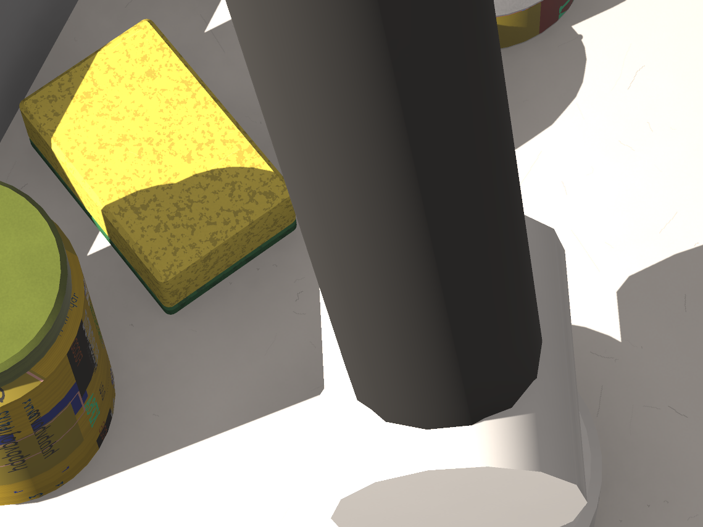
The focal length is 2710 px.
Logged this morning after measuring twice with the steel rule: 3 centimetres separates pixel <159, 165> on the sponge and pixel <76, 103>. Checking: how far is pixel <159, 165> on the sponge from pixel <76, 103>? 3 centimetres
